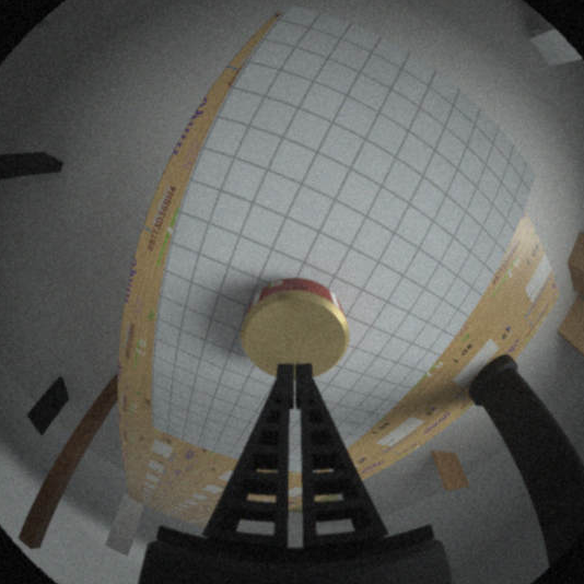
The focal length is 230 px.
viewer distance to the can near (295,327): 16.6 cm.
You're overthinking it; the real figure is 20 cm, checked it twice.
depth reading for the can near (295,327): 20 cm.
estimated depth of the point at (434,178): 18.1 cm.
